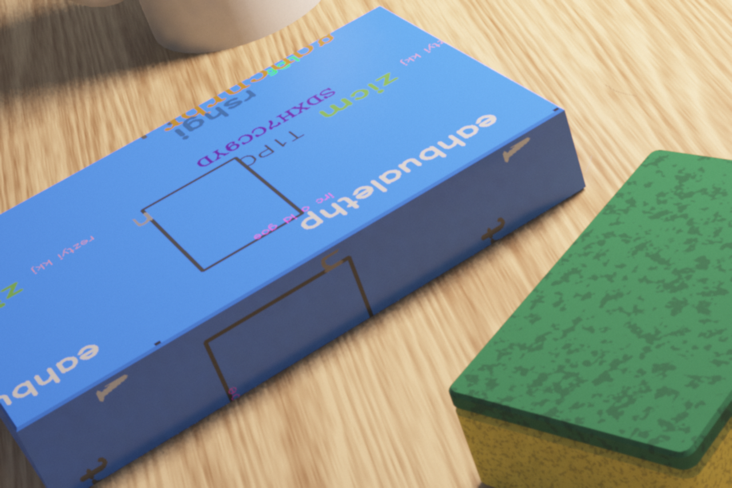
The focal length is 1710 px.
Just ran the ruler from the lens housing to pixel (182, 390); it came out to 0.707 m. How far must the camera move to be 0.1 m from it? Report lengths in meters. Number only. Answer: 0.607
